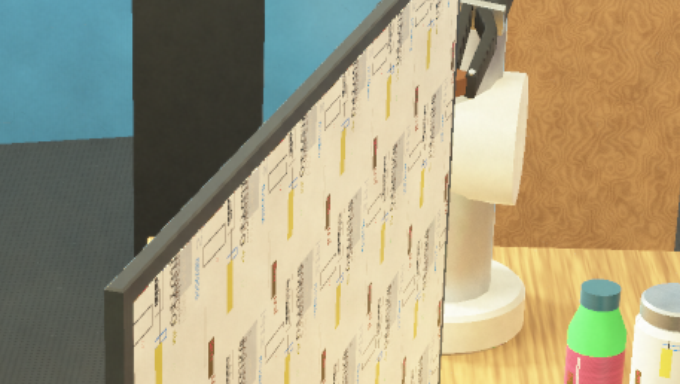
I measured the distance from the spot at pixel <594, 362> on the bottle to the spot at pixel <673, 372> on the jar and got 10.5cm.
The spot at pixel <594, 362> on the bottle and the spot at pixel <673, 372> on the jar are 10.5cm apart.
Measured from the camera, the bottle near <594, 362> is 164.3cm away.
